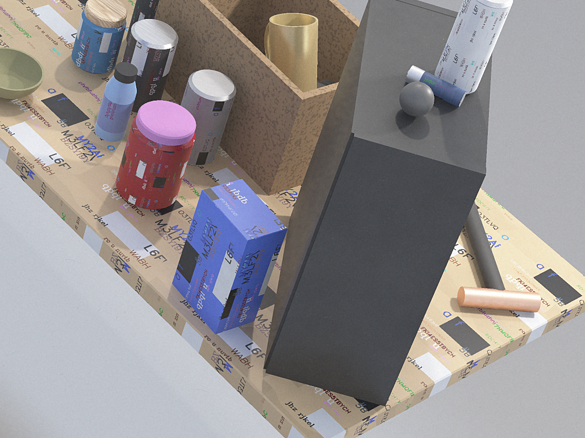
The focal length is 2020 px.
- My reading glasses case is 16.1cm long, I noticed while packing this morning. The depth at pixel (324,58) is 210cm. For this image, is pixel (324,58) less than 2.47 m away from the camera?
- Yes
